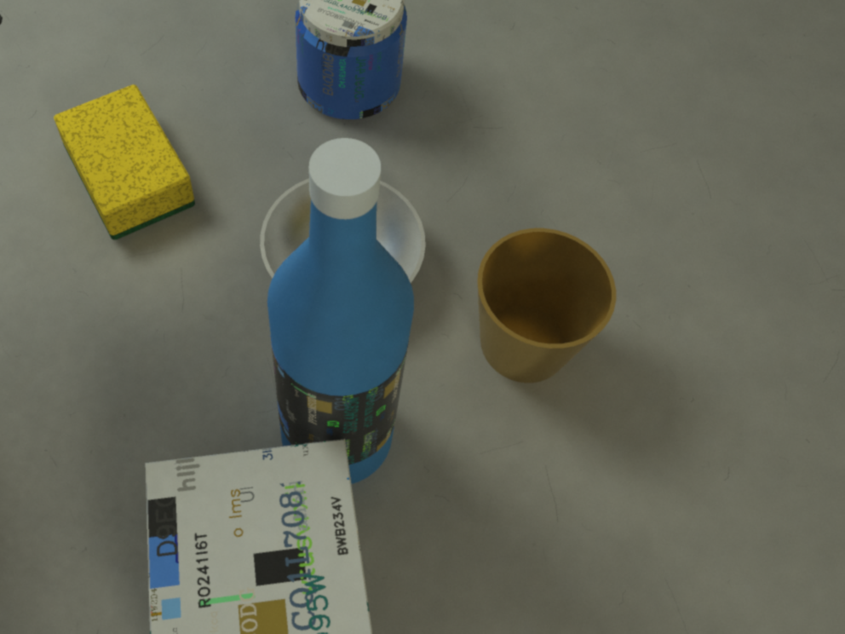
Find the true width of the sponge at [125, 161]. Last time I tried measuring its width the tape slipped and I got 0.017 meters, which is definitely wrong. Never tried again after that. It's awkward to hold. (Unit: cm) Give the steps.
Depth ≈ 73.0 cm
Edge pixels: (82, 181), (167, 139)
Apparent span = √((167 − 82)² + (181 − 139)²) = 95 px
Focal length ≈ 960 px
True span = depth × apparent span ÷ focal length = 73.0 × 95 ÷ 960 = 7.2 cm
